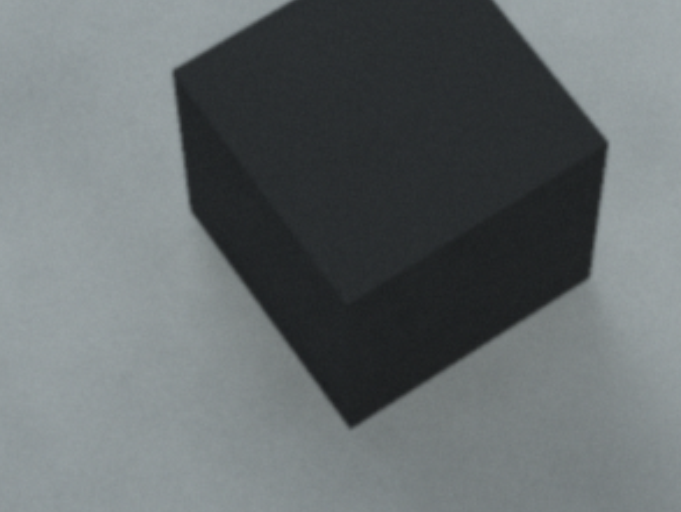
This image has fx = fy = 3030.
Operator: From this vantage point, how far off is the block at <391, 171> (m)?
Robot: The block at <391, 171> sits about 0.447 m away.
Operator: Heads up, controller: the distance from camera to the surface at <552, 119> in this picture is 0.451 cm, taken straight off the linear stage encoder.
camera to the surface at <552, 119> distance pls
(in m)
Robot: 0.451 cm can't be right. It looks like about 0.451 m.
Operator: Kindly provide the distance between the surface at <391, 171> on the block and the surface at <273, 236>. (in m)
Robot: Roughly 0.022 m in a straight line.
